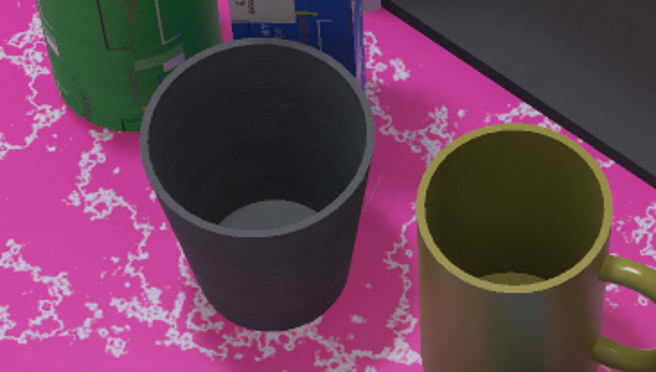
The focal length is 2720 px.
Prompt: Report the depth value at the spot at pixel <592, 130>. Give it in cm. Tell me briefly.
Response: Looks like 109.1 cm.

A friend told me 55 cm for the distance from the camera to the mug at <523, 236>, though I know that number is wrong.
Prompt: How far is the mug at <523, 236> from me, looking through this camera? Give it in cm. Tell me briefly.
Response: Maybe 104 cm.

